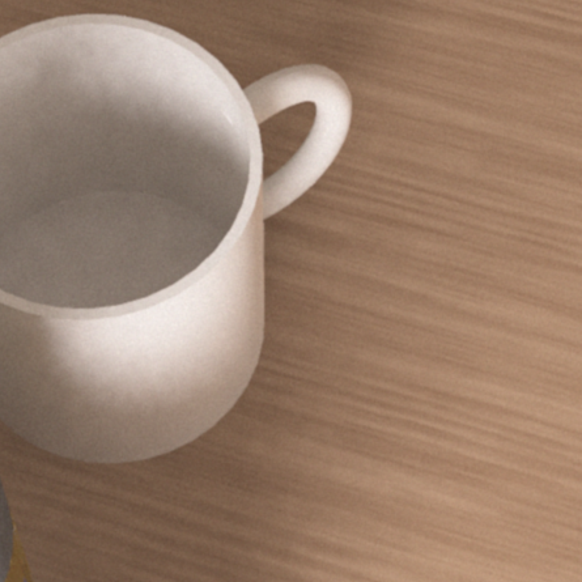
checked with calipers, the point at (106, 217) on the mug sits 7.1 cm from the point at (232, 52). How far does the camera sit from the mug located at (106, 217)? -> 65.7 cm from the camera.
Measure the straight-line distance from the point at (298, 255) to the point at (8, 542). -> I get 19.1 cm.
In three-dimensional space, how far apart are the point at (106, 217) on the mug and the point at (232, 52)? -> Straight line: 7.1 cm.
